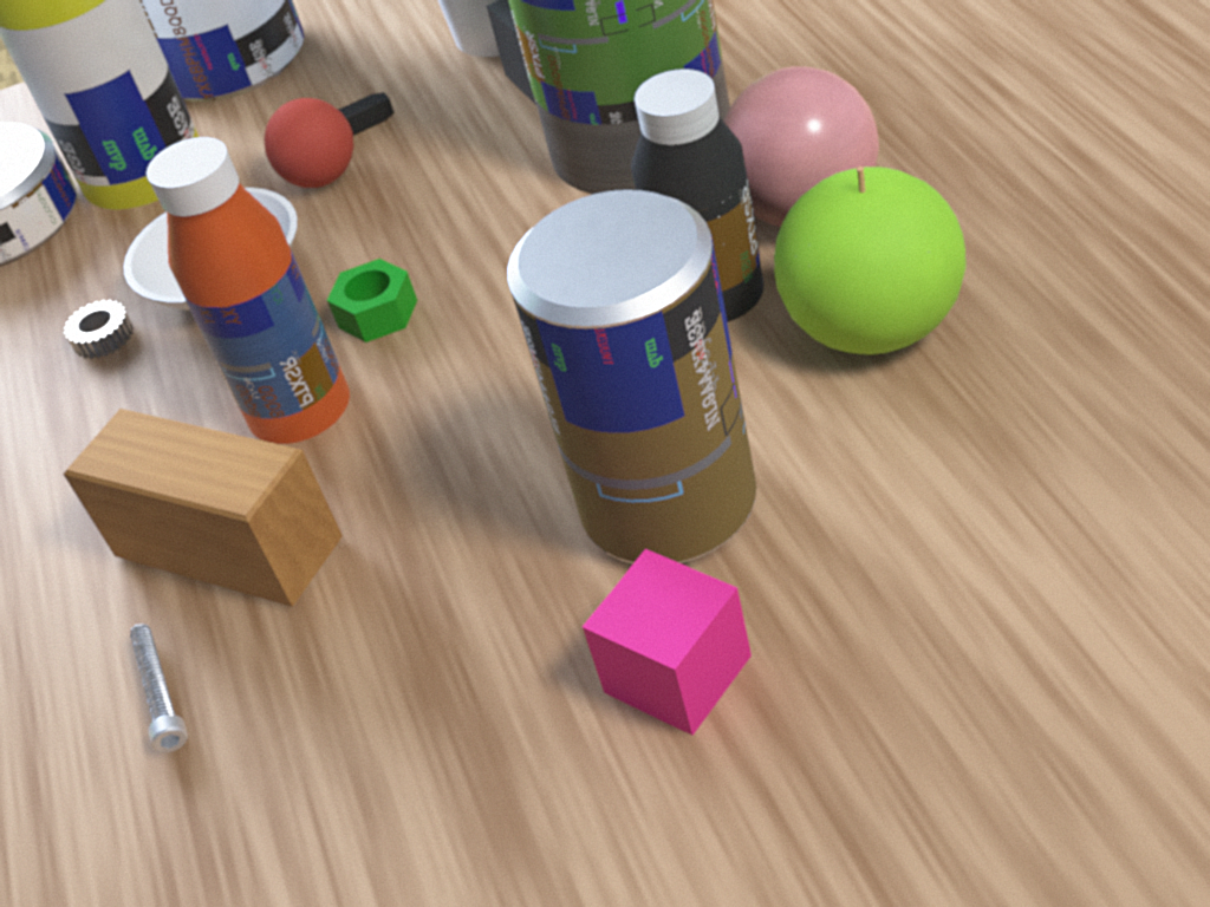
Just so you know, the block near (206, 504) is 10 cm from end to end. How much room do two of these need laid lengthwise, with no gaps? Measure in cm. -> Going by the figure you gave, it's 20 cm.
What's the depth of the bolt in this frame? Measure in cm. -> The camera is 54.7 cm from the bolt.
